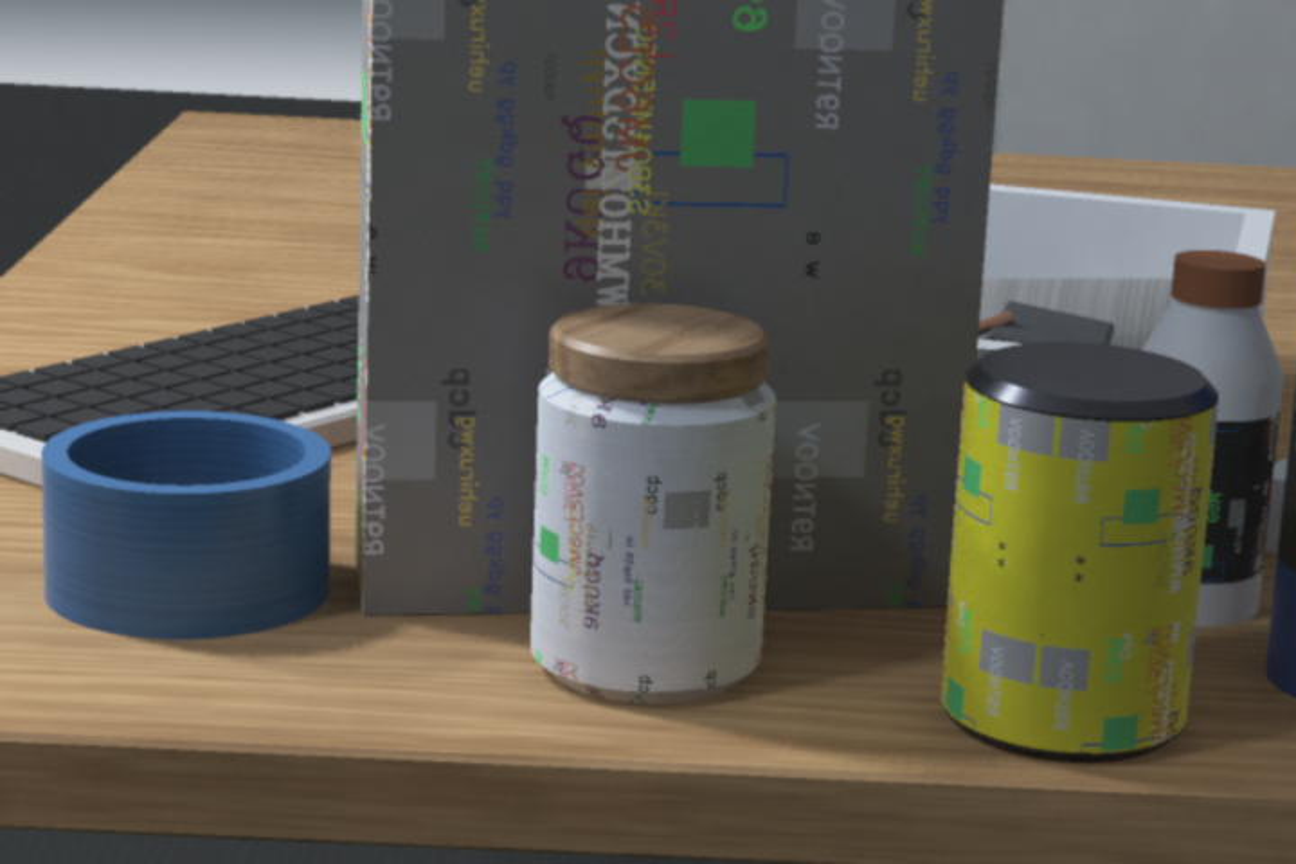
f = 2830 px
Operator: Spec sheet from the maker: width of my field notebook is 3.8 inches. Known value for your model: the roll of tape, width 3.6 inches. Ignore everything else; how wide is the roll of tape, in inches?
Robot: 3.6 inches
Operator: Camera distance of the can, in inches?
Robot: About 32.6 inches
